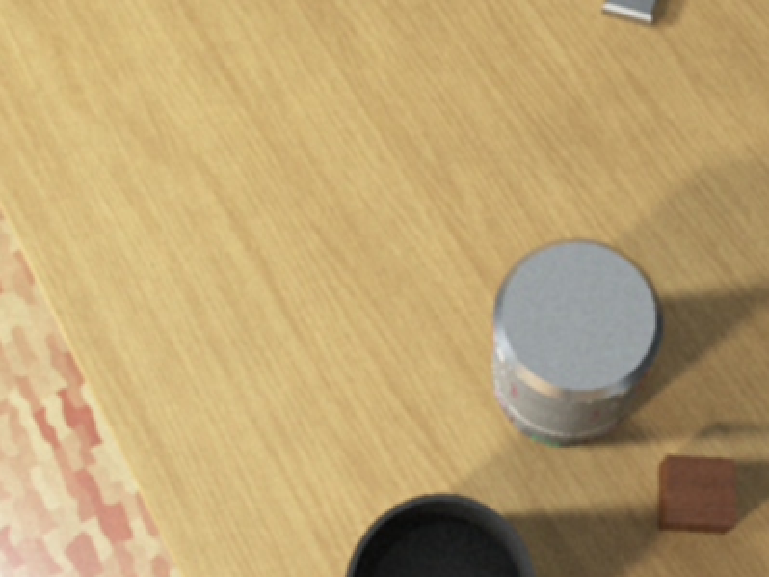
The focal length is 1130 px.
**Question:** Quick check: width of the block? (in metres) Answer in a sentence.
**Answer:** Width-wise, the block comes in at 0.036 meters.

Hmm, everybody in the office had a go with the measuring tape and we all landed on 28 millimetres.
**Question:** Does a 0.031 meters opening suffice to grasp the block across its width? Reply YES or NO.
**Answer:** YES.

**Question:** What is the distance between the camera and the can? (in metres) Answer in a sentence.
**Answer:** The camera is separated from the can by 0.378 meters.

